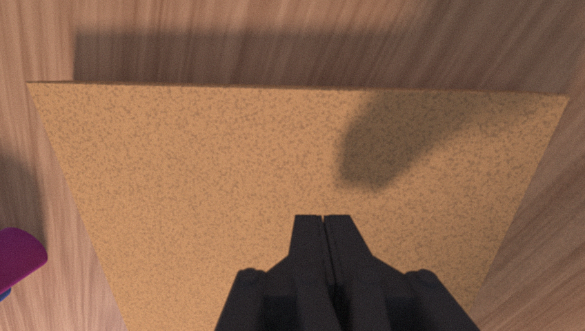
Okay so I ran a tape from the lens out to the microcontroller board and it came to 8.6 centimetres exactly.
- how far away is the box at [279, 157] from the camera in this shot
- about 10.3 centimetres
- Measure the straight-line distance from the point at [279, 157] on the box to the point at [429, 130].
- about 6.4 centimetres
